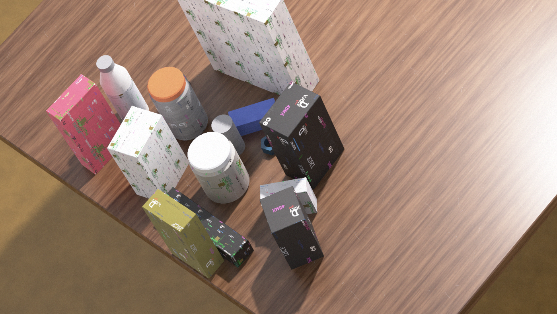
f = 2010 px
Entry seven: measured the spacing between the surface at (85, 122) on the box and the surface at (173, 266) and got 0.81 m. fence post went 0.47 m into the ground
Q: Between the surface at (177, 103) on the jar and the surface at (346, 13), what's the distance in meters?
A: 0.29 m
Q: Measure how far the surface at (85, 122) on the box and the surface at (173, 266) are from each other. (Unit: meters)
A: 0.81 m
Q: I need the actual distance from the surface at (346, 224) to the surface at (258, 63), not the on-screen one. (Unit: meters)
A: 0.26 m
